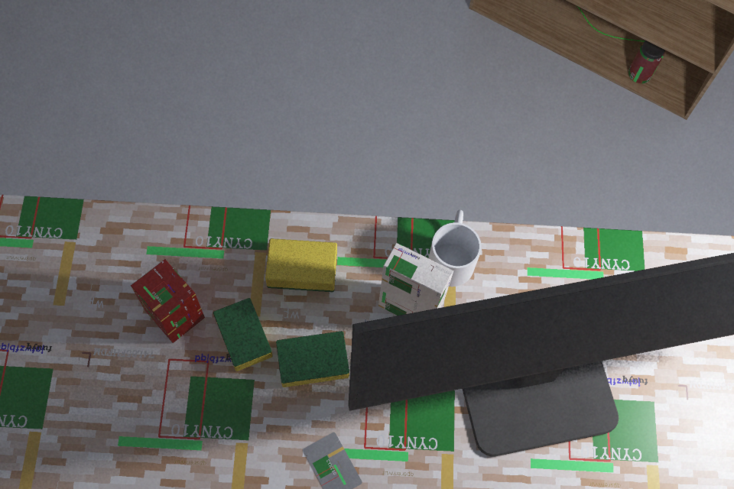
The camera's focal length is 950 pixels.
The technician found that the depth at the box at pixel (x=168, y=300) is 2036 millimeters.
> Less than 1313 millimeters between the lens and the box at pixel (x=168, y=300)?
no
